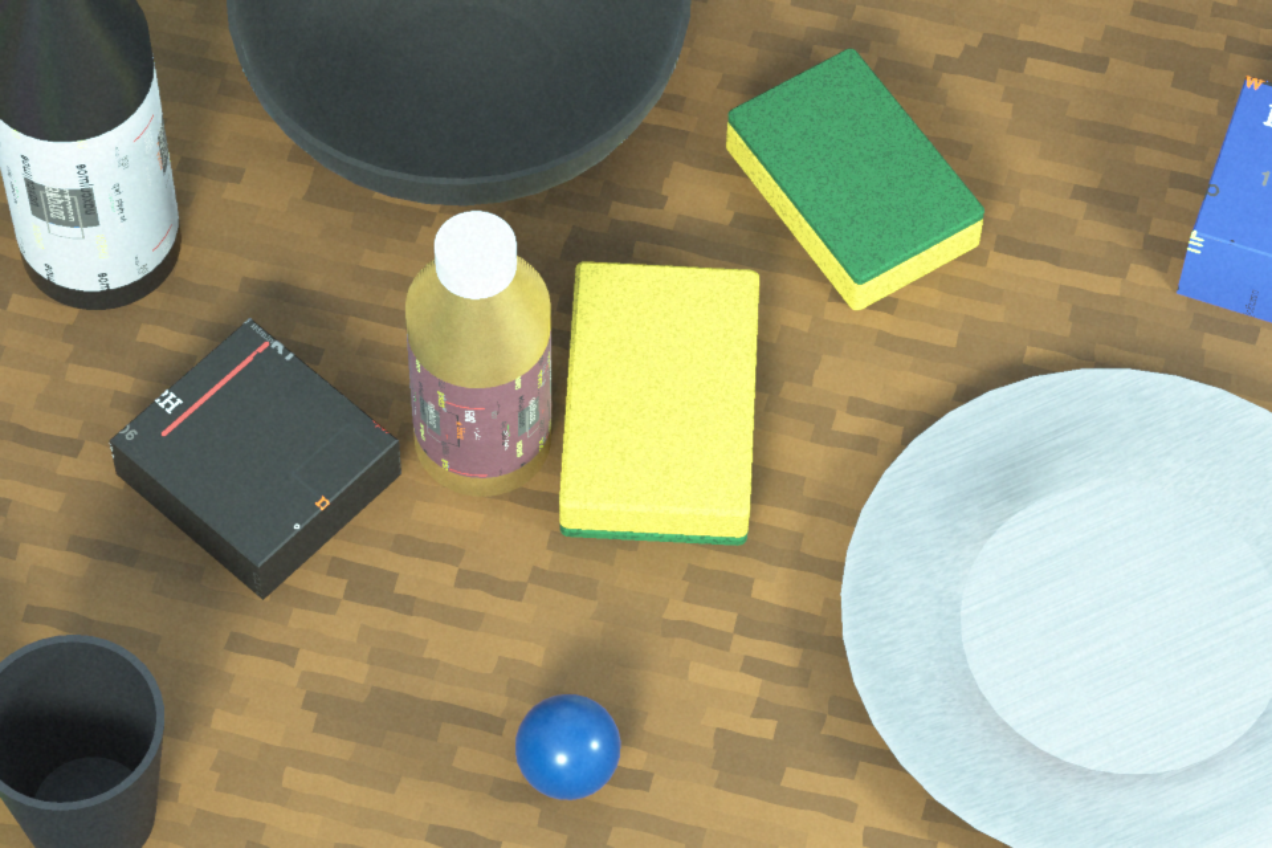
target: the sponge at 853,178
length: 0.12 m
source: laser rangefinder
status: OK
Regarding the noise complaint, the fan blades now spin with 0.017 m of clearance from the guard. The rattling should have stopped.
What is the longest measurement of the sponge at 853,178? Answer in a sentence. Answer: The overall length of the sponge at 853,178 works out to 0.12 m.
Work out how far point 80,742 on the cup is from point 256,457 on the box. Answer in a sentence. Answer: The straight-line distance between point 80,742 on the cup and point 256,457 on the box is 0.16 m.
